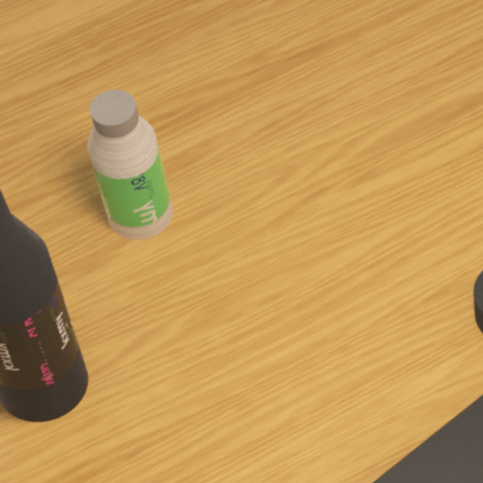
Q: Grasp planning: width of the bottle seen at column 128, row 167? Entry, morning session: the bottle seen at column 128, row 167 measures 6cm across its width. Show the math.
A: Real span ~ 6.0 cm (as stated)
So the width is 6.0 cm.
